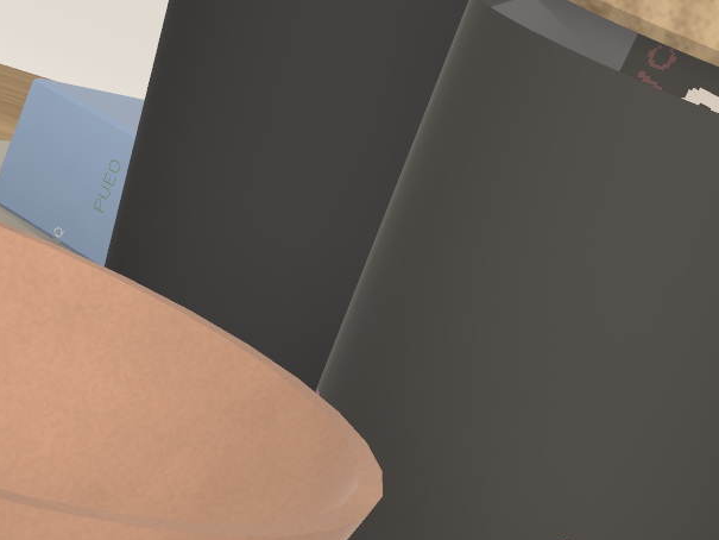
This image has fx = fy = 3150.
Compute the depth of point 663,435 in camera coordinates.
40.1 cm
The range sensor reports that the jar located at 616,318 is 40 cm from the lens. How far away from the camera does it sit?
40 cm
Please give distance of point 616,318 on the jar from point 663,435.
1.7 cm
